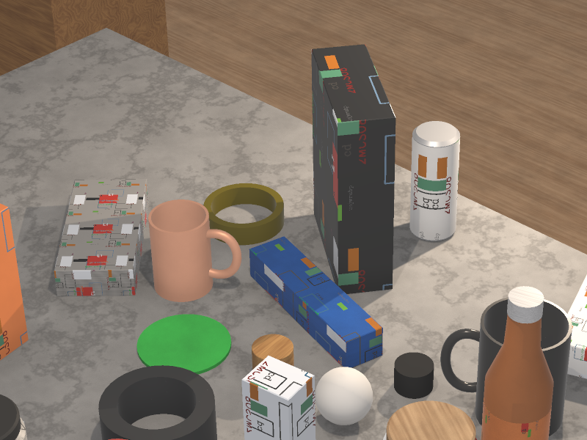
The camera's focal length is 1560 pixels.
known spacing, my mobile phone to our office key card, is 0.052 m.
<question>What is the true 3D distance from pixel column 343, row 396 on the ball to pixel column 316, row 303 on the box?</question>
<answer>0.16 m</answer>
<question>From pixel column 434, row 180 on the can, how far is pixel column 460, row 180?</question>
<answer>1.49 m</answer>
